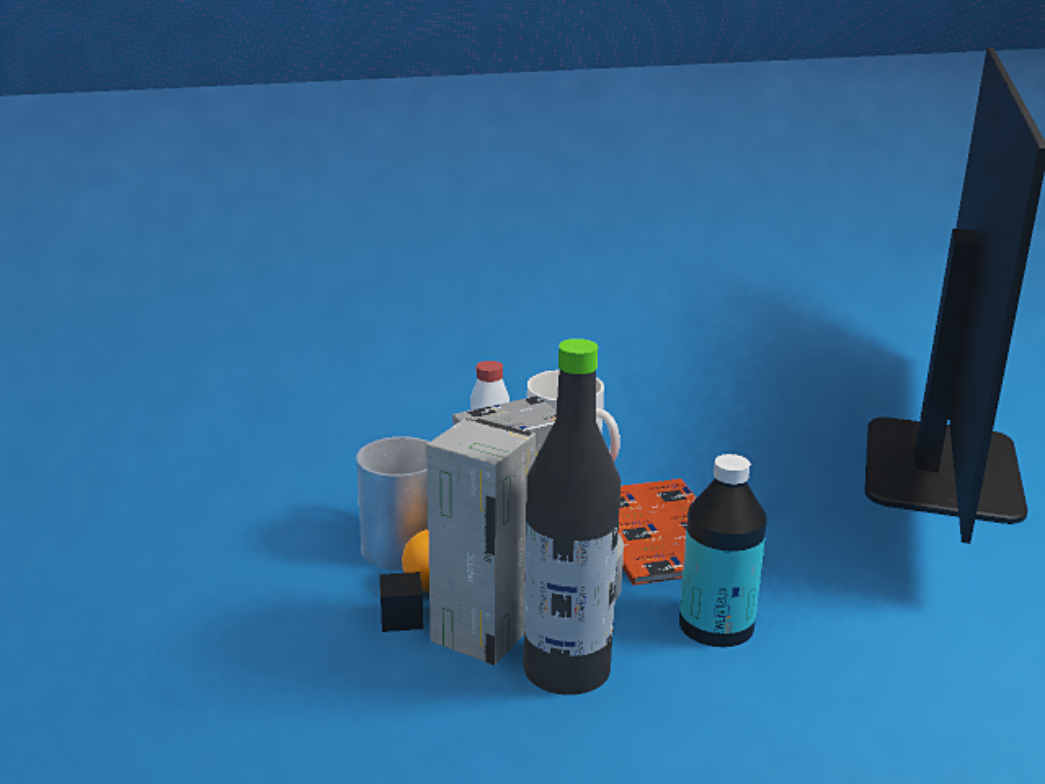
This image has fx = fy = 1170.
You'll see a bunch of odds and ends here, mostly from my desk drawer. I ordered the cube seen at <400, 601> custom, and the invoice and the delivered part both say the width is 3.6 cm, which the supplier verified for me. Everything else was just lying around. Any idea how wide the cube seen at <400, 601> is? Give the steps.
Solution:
Actual size = 3.6 cm (as stated)
Answer: 3.6 cm
